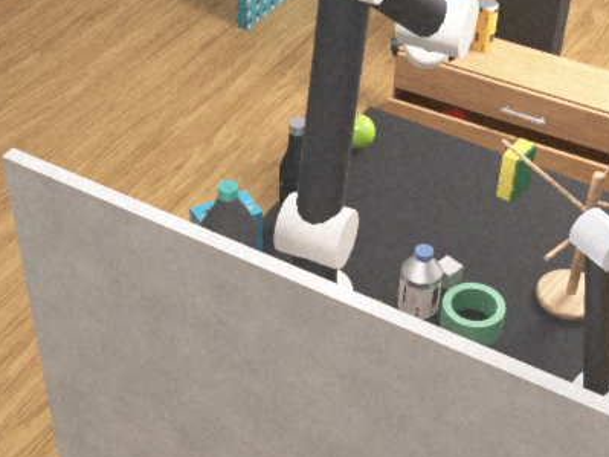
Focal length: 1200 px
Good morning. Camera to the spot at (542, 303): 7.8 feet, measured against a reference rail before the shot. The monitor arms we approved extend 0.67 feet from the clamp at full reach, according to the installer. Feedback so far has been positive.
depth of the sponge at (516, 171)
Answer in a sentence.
The camera is 7.6 feet from the sponge at (516, 171).
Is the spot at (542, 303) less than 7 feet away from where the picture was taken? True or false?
False.
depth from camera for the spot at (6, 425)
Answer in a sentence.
That's 11.3 feet.
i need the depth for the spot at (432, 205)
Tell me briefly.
Depth: 8.6 feet.
